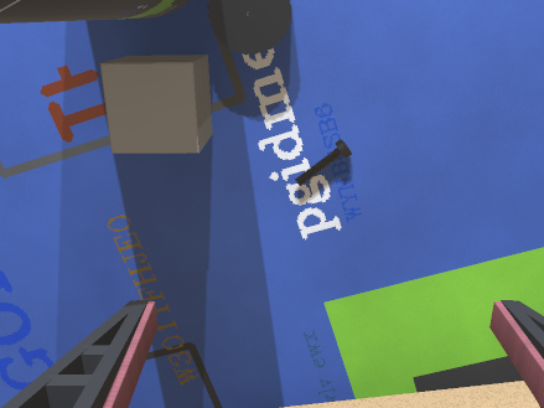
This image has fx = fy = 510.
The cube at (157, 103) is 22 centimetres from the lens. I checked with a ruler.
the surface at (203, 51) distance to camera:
25 centimetres
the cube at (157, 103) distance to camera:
22 centimetres
